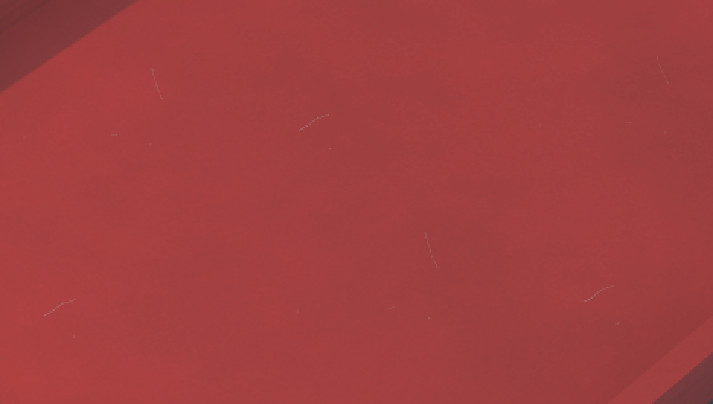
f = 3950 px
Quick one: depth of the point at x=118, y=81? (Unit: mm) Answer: ~835 mm
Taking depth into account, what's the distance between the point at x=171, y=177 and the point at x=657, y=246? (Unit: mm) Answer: ~101 mm
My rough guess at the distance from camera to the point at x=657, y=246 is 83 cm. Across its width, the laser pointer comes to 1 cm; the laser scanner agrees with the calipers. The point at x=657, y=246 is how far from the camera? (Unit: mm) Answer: ~802 mm
